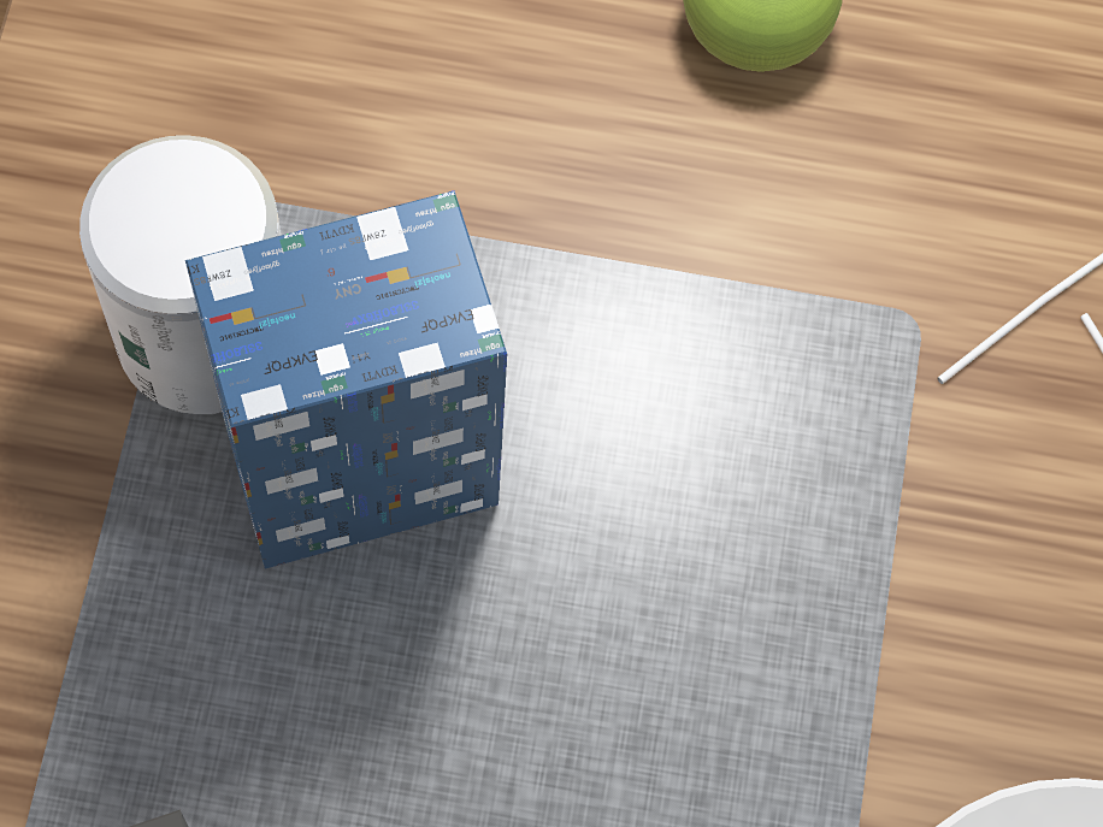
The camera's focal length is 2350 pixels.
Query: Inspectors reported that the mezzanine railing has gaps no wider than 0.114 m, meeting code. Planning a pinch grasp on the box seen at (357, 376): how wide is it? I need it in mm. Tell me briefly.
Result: Roughly 99 millimeters.
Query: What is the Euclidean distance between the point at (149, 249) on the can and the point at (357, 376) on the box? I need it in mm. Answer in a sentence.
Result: It's about 117 millimeters.
